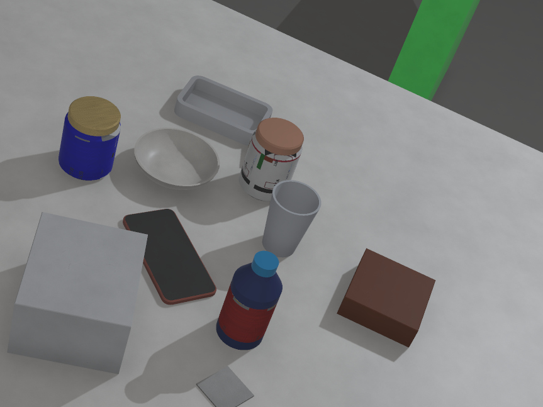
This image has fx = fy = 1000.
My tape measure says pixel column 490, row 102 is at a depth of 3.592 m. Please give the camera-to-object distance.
The stated value is 3.592 m.
